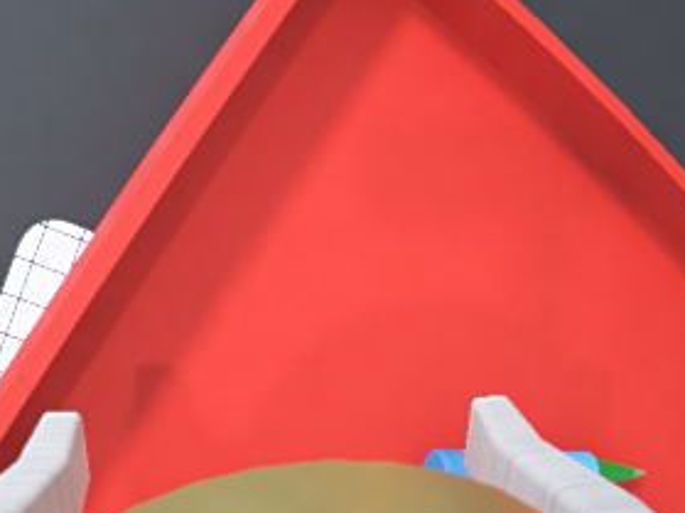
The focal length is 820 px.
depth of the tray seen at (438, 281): 10 inches
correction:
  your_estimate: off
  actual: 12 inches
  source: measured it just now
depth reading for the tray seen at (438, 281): 12 inches
